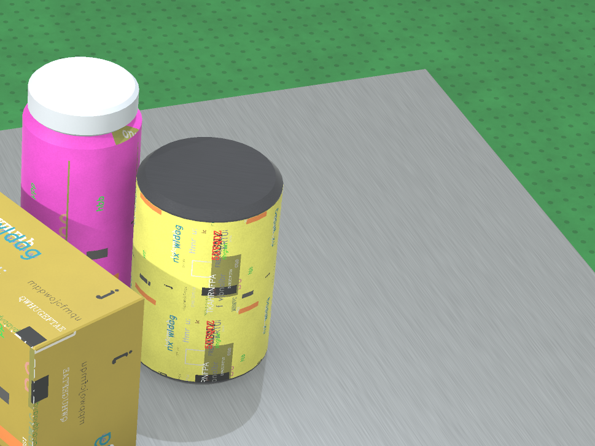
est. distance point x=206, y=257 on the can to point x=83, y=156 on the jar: 3.1 in
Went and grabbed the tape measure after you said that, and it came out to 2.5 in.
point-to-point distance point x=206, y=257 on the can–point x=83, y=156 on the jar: 2.5 in
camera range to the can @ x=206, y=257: 37.9 in
